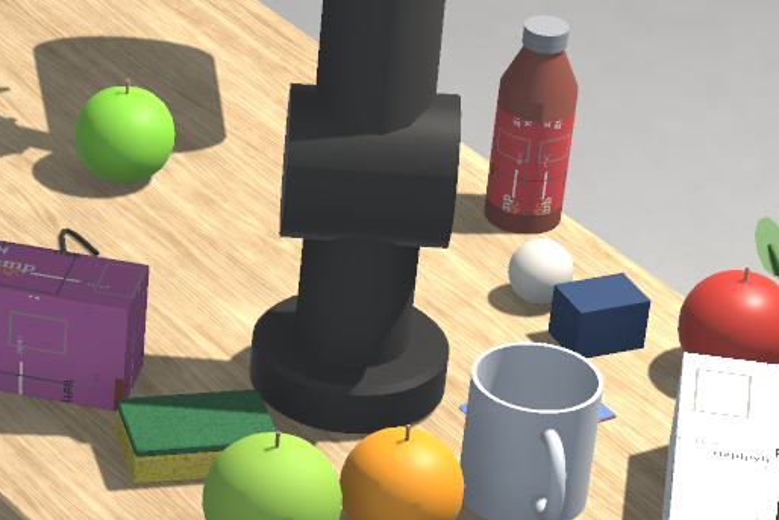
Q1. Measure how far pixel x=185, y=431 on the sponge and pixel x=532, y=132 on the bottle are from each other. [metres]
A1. 0.39 meters.

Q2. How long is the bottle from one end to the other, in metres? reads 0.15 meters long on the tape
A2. 0.15 meters.

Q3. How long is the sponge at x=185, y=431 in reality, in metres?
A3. 0.09 meters.

